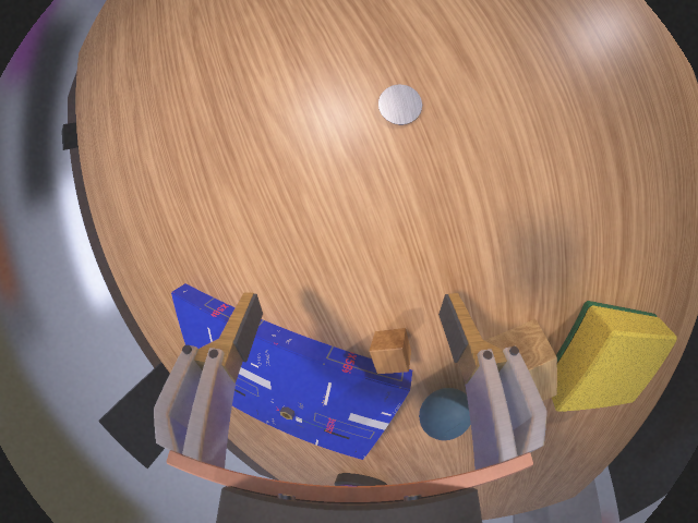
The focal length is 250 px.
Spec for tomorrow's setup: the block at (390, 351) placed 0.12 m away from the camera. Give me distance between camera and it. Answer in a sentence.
In camera coordinates, the block at (390, 351) has a depth of 0.141 m.

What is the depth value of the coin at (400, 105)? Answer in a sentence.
Measured from the camera, the coin at (400, 105) is 0.107 m away.

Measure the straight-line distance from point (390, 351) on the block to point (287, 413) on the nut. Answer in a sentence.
The vector from point (390, 351) on the block to point (287, 413) on the nut has a length of 0.135 m.

